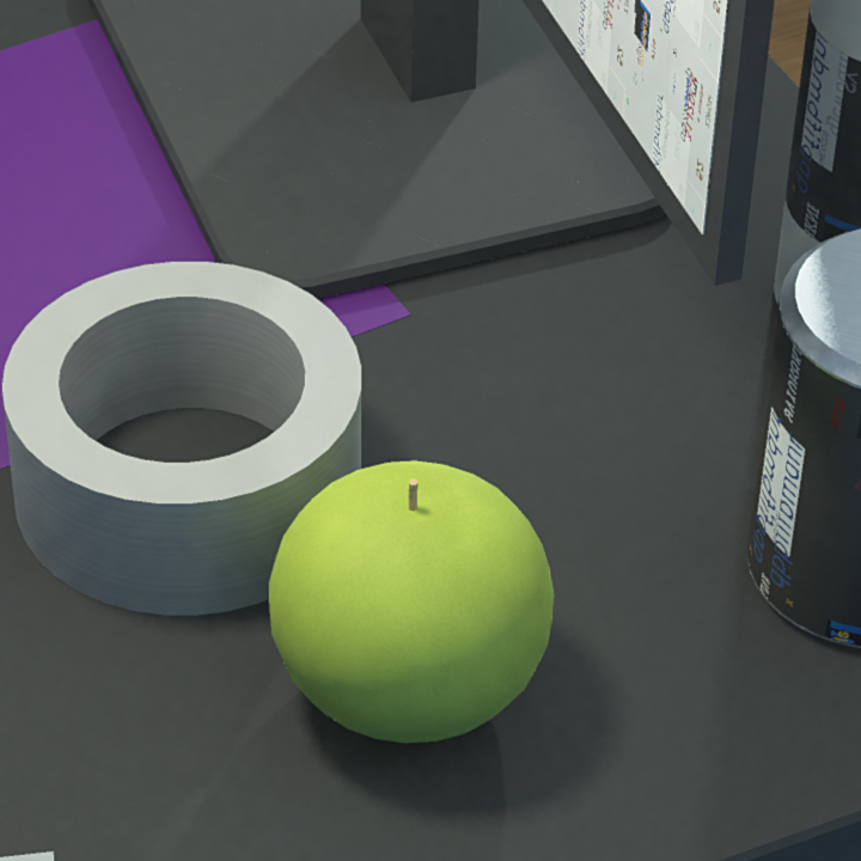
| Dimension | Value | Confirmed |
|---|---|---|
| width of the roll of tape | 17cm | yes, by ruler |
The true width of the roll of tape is 17cm.
